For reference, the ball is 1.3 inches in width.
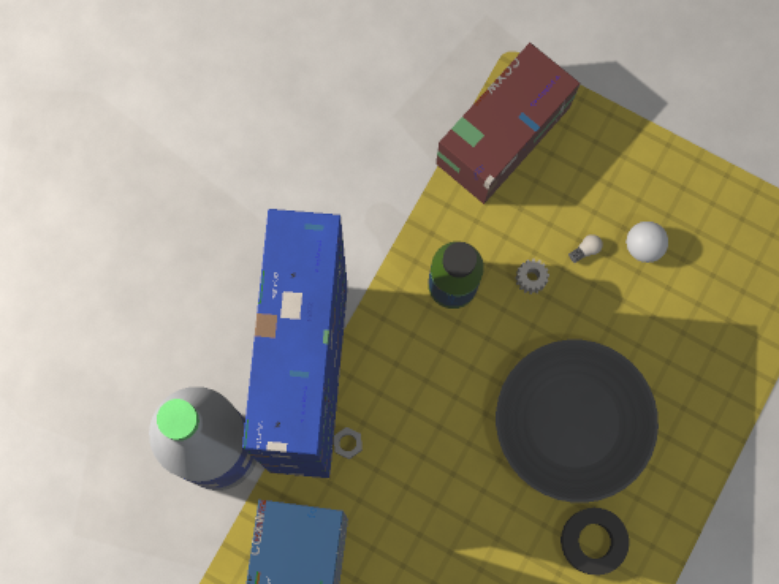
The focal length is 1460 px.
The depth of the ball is 48.4 inches.
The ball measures 1.3 inches across.
